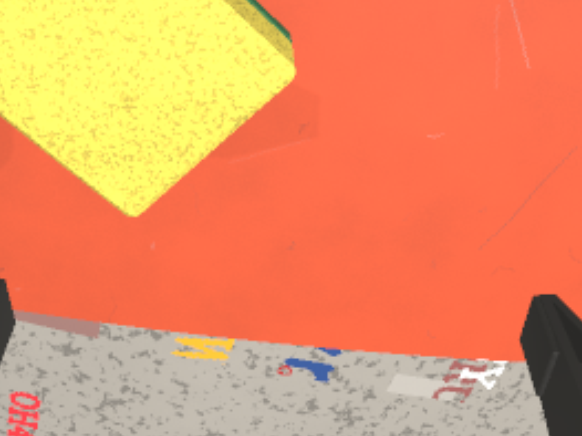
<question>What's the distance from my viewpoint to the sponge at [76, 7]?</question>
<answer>About 17.1 centimetres.</answer>
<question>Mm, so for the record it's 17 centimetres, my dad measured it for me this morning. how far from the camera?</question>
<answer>17 centimetres.</answer>
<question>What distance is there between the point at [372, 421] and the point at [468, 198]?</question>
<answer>About 10.8 centimetres.</answer>
